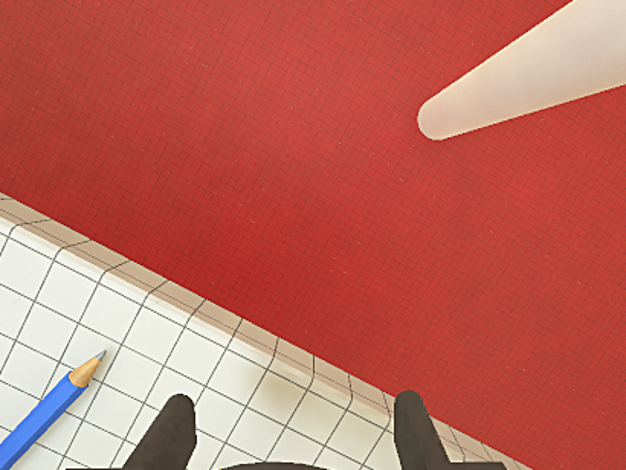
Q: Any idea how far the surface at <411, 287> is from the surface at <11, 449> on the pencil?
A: approx 885 millimeters
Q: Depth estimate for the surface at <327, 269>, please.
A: Its depth is about 998 millimeters.
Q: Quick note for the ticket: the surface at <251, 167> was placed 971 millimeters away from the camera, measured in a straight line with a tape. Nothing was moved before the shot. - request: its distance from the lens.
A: Using the given value, 971 millimeters.
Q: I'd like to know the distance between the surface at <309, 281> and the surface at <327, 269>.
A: Straight line: 51 millimeters.
